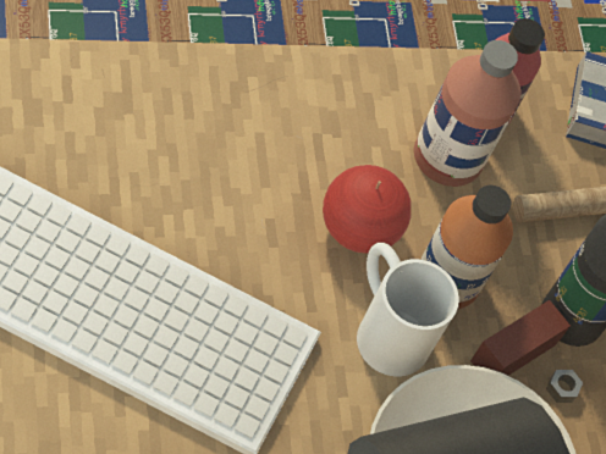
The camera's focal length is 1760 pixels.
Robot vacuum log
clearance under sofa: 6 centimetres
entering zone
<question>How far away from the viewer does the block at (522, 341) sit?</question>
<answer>roughly 151 centimetres</answer>
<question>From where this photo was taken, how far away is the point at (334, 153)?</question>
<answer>roughly 162 centimetres</answer>
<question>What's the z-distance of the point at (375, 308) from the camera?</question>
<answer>roughly 147 centimetres</answer>
